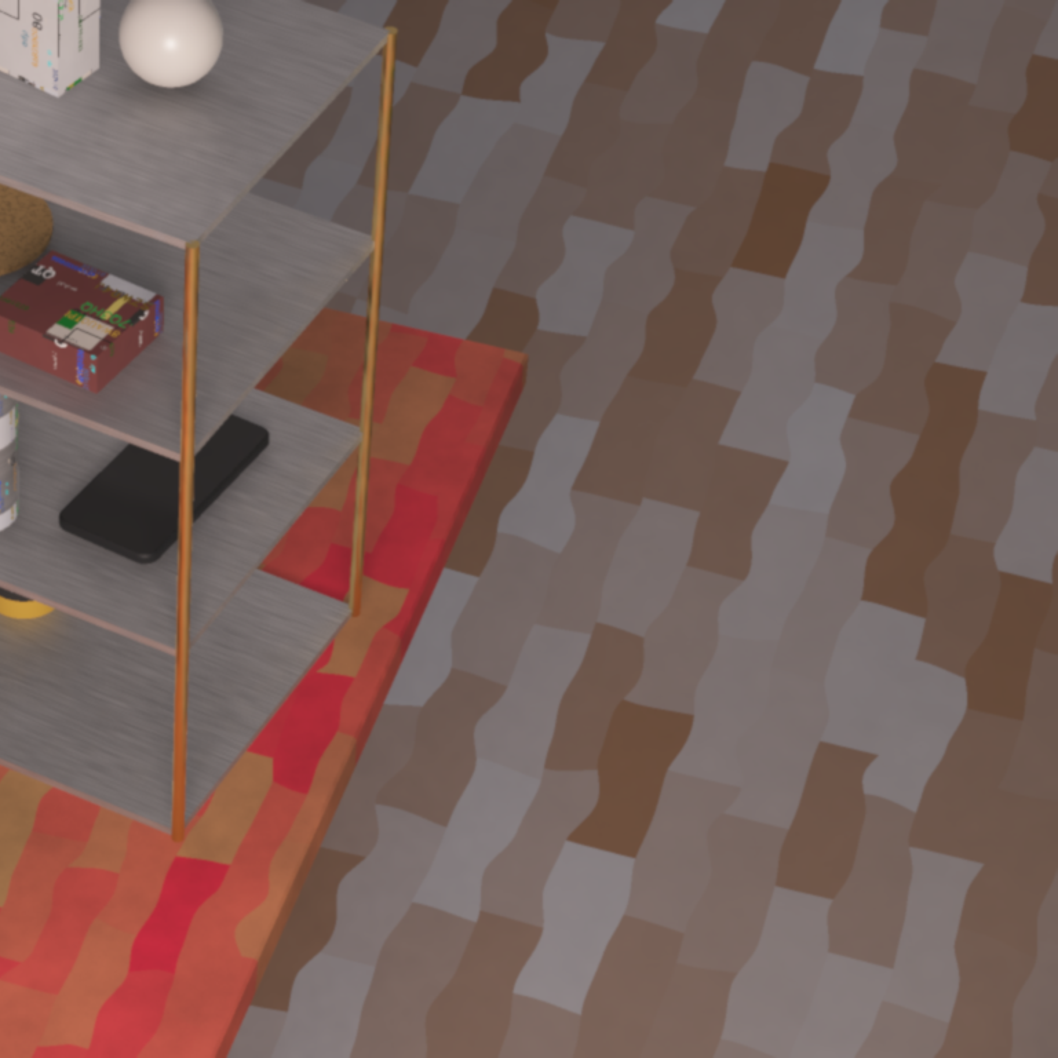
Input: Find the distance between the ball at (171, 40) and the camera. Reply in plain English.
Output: Roughly 227 centimeters.
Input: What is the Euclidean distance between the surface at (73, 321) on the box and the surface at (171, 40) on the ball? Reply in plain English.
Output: 18 centimeters or so.
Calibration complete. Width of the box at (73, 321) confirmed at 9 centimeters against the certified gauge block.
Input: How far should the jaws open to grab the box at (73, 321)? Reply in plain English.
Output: Using the given value, 9 centimeters.
